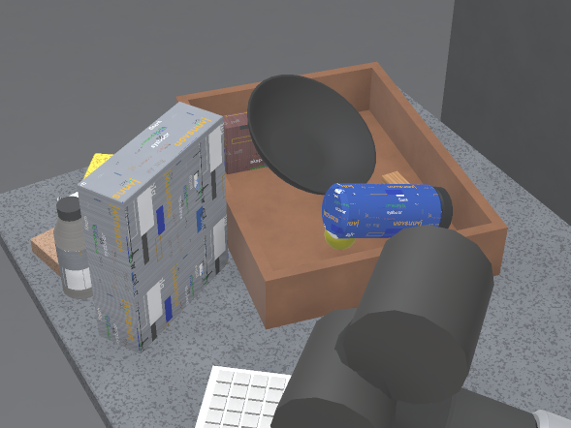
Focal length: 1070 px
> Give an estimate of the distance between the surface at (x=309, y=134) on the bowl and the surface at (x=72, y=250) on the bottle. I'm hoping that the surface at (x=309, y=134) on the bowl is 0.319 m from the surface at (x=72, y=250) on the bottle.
0.38 m
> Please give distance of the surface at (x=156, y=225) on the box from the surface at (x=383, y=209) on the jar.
0.285 m
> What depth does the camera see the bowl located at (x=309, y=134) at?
1.432 m
